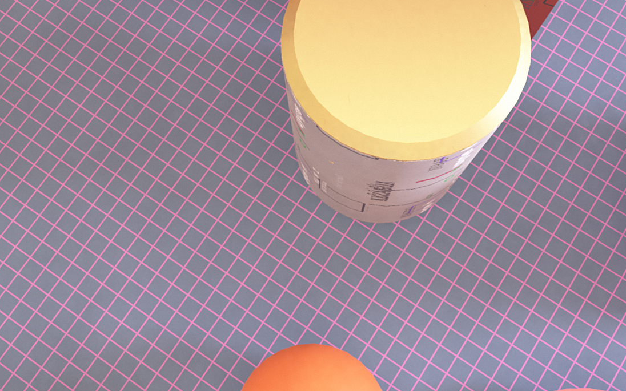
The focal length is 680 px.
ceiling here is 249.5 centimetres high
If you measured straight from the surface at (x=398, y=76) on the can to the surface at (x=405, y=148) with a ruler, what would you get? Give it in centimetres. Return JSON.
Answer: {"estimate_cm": 2.1}
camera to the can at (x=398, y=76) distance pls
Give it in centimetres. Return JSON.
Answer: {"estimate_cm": 19.4}
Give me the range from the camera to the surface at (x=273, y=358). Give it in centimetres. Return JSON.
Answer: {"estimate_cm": 24.8}
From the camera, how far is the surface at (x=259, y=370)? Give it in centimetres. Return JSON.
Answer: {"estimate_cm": 24.7}
